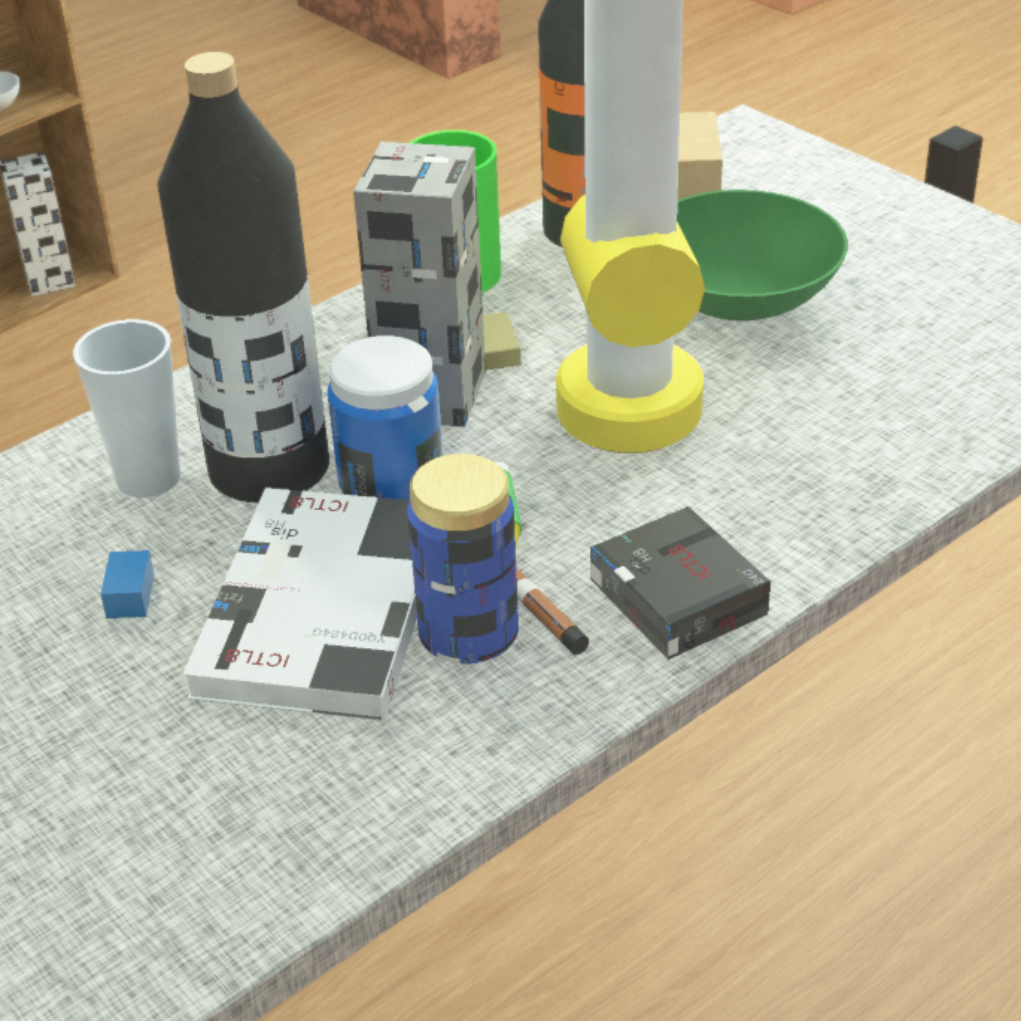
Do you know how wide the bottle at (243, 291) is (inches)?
3.4 in

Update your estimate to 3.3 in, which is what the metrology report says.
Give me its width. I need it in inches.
3.3 in

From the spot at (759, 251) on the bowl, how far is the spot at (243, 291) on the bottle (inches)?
19.2 in

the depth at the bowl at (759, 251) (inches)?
55.2 in

